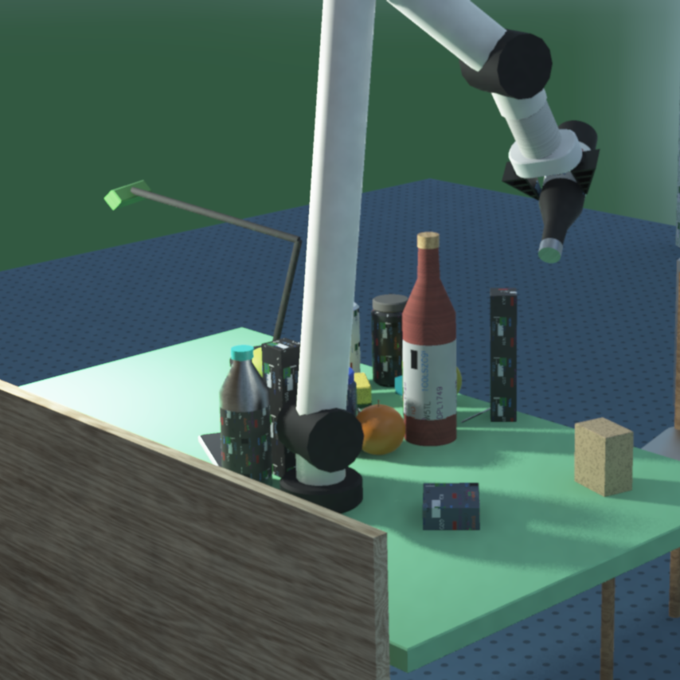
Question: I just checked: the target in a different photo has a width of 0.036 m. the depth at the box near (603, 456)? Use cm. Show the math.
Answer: Physical size ≈ 7.8 cm
Edges: (575, 456), (632, 457)
Apparent size = √((632 − 575)² + (457 − 456)²) = 57 px
Focal length ≈ 1820 px
Distance from the camera = focal length × physical size ÷ apparent size = 1820 × 7.8 ÷ 57 = 249.1 cm
